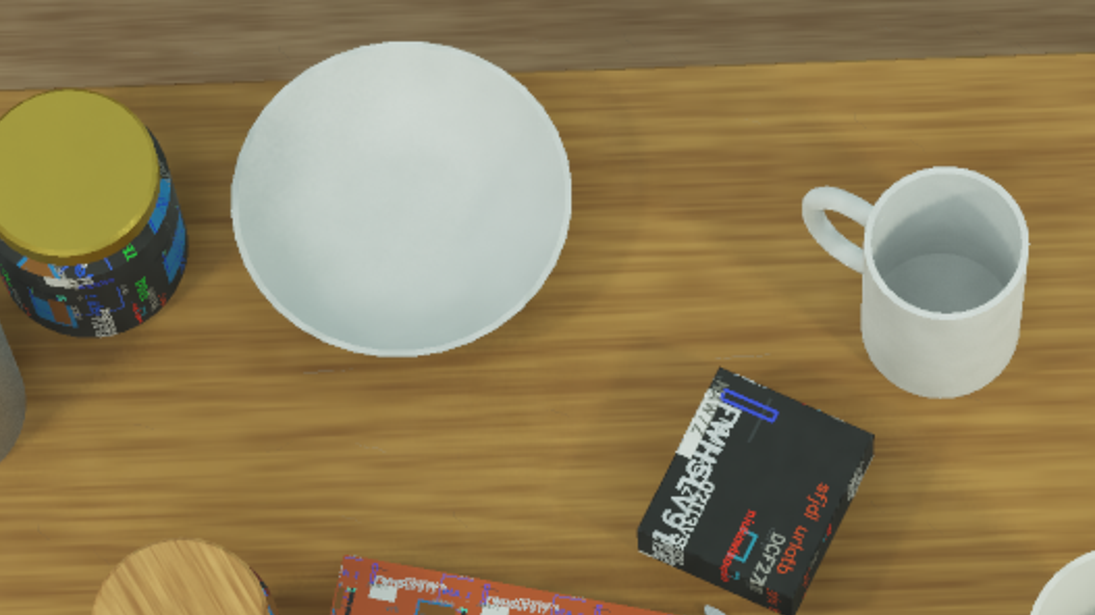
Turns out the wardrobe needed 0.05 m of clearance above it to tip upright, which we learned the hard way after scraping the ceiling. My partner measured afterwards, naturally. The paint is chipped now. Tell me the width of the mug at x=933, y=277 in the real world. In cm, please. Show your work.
Depth ≈ 221.1 cm
Endpoints: (863, 305), (1026, 226)
Apparent span = √((1026 − 863)² + (305 − 226)²) = 181 px
Focal length ≈ 5030 px
True span = depth × apparent span ÷ focal length = 221.1 × 181 ÷ 5030 = 8.0 cm
